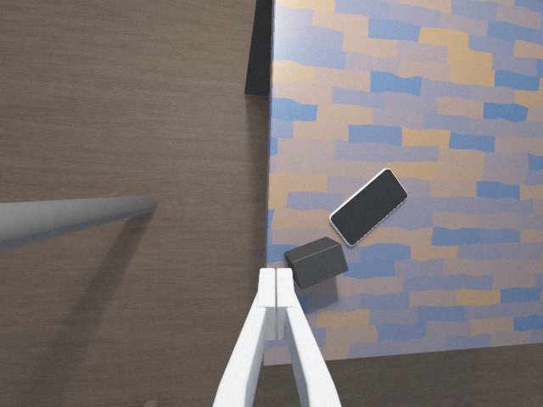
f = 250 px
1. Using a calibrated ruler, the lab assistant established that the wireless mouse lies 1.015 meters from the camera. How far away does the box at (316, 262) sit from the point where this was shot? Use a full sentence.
The box at (316, 262) has a depth from the camera of 0.41 meters.
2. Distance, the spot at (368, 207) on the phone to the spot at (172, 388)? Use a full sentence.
Measured in 3D, the distance from the spot at (368, 207) on the phone to the spot at (172, 388) is 1.541 meters.
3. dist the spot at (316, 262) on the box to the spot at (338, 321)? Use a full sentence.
The vector from the spot at (316, 262) on the box to the spot at (338, 321) has a length of 0.173 meters.
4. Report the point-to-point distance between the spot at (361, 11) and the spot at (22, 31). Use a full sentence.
A straight line from the spot at (361, 11) to the spot at (22, 31) would be 1.585 meters long.
